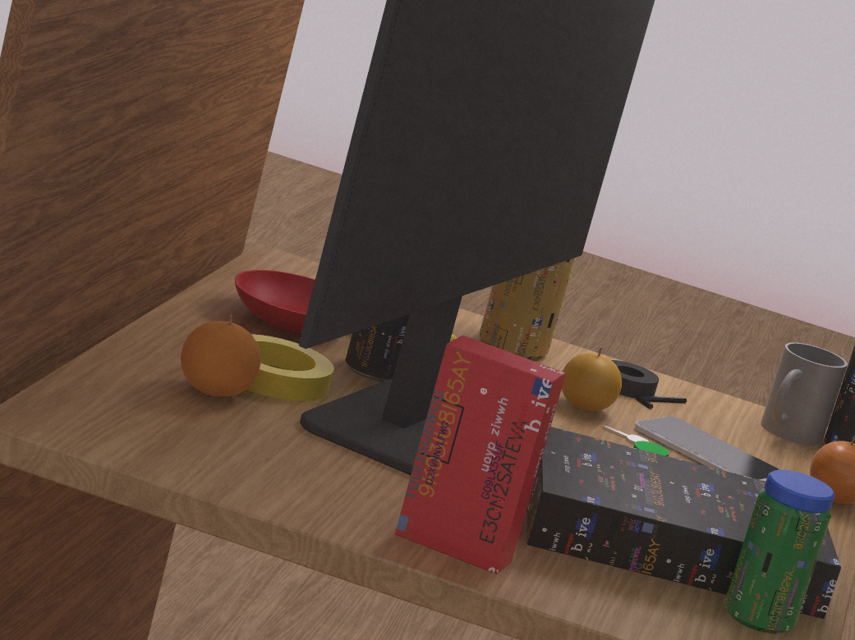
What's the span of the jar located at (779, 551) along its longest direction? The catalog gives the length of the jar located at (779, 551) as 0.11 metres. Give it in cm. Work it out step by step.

Physical size ≈ 11.0 cm (as stated)
There's nothing to calculate: the length is 11.0 cm.
